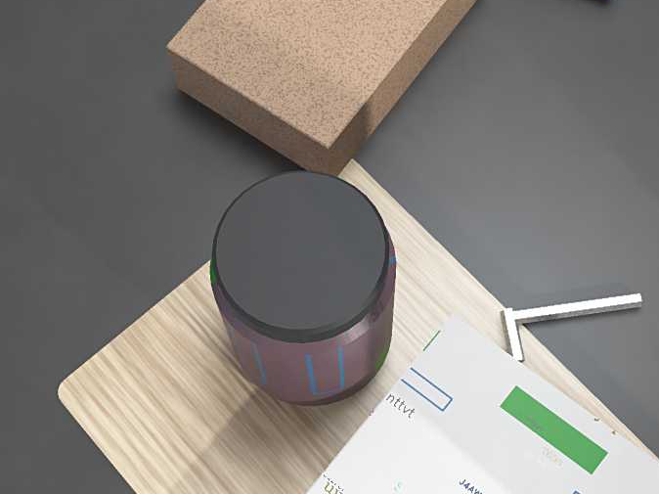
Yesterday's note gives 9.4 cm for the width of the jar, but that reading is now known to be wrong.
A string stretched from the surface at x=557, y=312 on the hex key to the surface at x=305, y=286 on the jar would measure 16.6 cm.
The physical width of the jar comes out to 8 cm.
